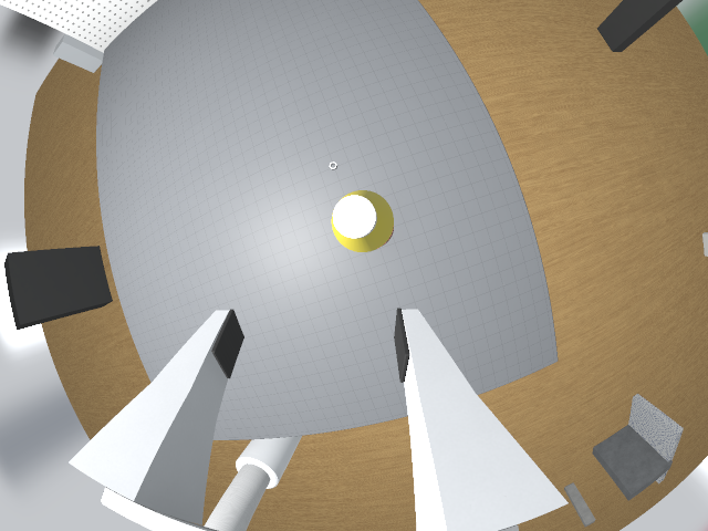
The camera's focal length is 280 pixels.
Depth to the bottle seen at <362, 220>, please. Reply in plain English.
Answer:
About 19 cm.
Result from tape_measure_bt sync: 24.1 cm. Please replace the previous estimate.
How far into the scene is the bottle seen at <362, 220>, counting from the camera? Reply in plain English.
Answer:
Depth: 24.1 cm.
